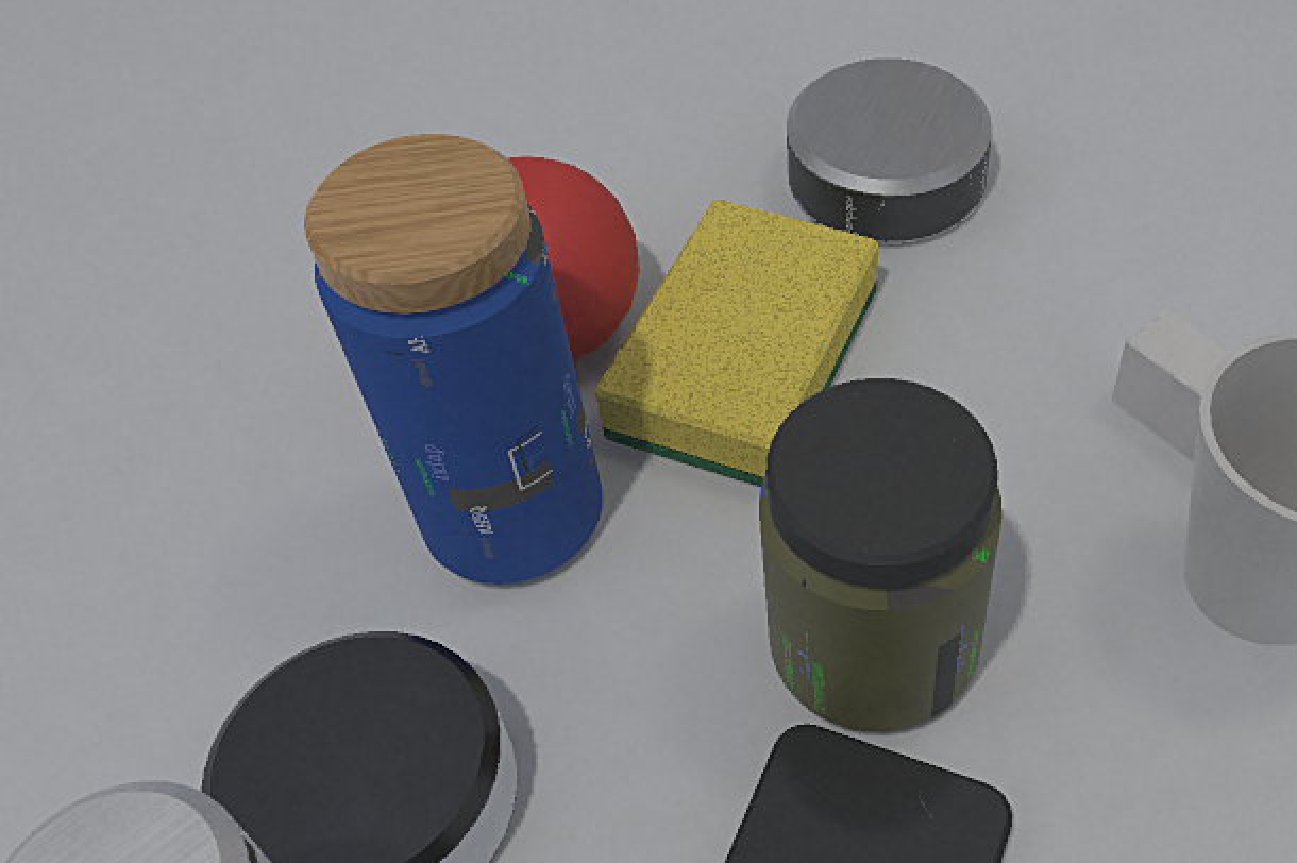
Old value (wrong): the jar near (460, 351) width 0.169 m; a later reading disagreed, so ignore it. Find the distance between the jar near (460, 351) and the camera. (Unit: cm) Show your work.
Actual size ≈ 6.1 cm
Edge pixels: (363, 400), (559, 317)
Size in the image = √((559 − 363)² + (400 − 317)²) = 213 px
Focal length ≈ 1390 px
Distance from the camera = focal length × actual size ÷ size in the image = 1390 × 6.1 ÷ 213 = 39.8 cm
